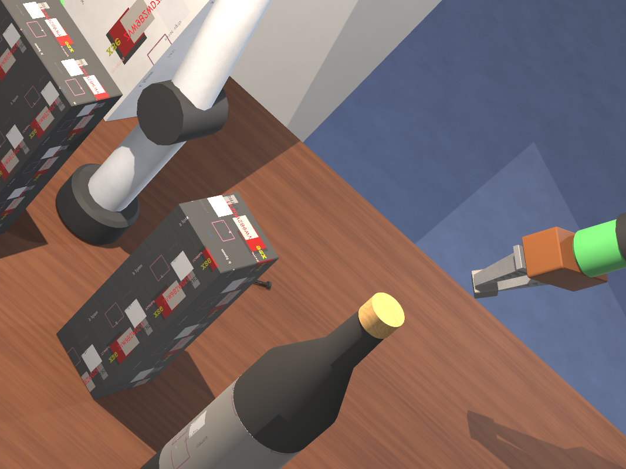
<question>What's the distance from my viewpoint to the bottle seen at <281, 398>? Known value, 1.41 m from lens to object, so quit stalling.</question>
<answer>1.41 m</answer>
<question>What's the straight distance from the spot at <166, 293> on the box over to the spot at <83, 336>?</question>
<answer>roughly 0.11 m</answer>
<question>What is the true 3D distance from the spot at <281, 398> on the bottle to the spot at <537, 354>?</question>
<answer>roughly 1.91 m</answer>
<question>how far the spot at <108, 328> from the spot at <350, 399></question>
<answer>roughly 0.31 m</answer>
